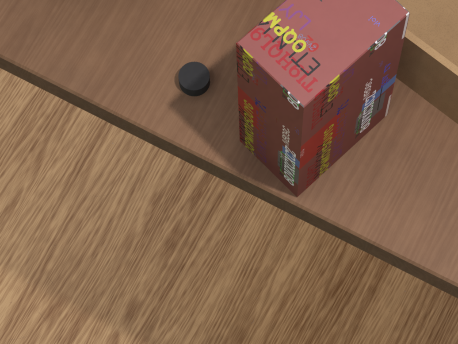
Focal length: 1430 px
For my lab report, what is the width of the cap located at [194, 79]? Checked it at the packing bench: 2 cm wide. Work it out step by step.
Real span ~ 2.0 cm (your figure)
No estimate is needed, so the answer is 2.0 cm.
